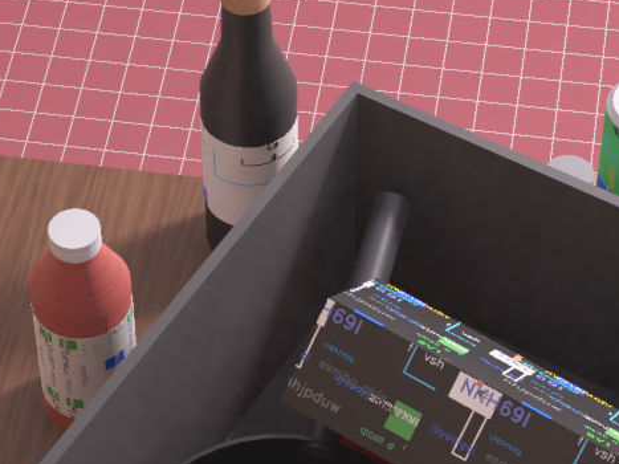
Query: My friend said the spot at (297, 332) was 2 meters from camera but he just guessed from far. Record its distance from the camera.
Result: 1.67 meters
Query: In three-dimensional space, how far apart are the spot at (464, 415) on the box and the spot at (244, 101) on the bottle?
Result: 0.29 meters
